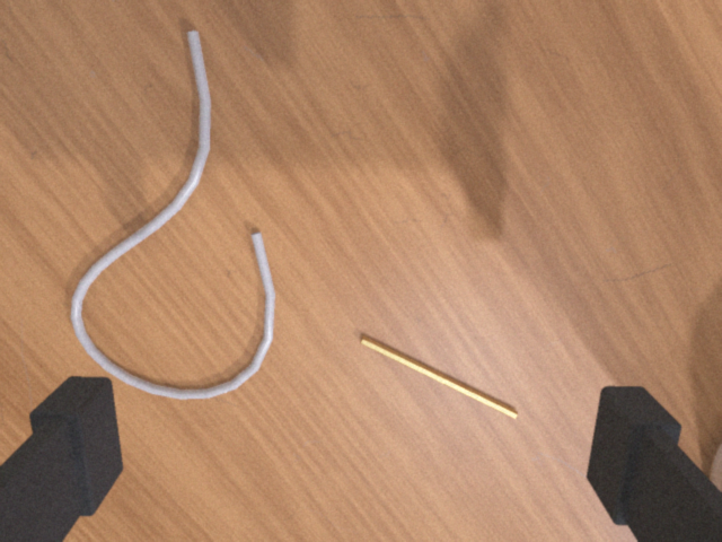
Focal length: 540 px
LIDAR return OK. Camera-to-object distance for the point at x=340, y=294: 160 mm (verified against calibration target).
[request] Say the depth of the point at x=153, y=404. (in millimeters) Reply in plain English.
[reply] That's 171 mm.
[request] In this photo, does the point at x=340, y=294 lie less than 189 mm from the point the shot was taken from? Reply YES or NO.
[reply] YES
